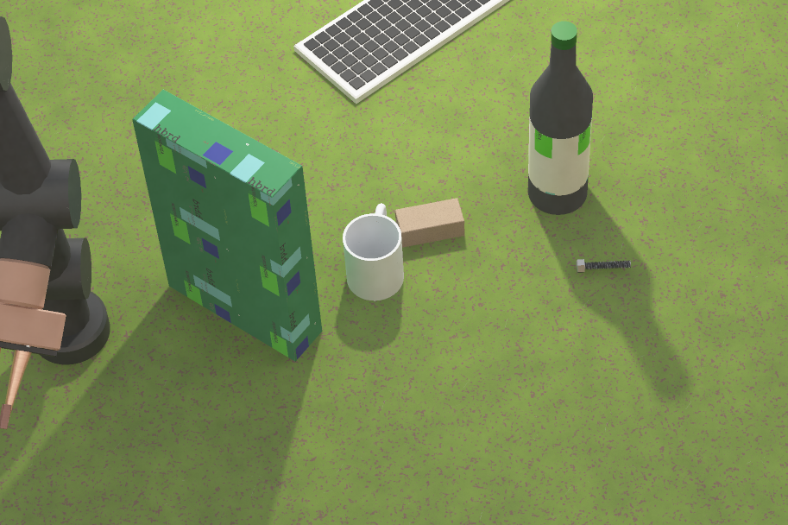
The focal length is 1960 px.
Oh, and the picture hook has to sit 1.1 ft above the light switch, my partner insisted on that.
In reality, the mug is 0.2 ft wide.
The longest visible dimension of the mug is 0.3 ft.
